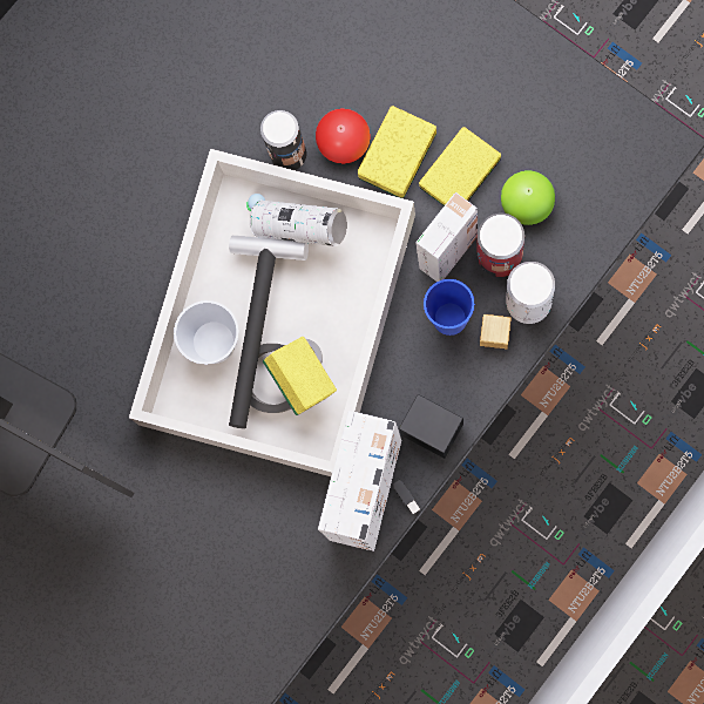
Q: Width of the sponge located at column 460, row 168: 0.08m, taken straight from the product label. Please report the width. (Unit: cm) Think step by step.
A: True span = 8.0 cm (your figure)
So the width is 8.0 cm.
